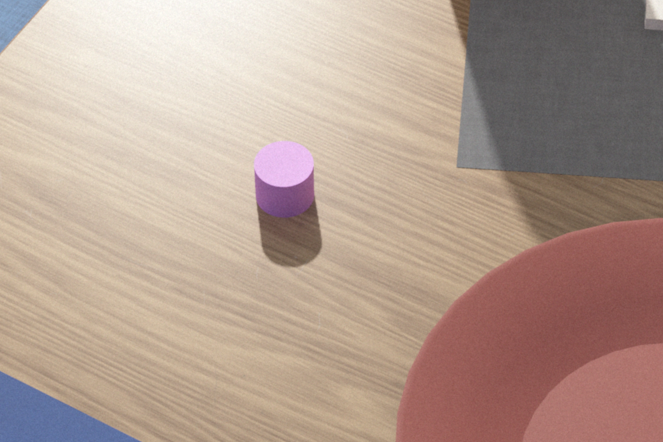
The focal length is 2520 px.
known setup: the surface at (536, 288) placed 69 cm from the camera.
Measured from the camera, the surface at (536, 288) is 69 cm away.
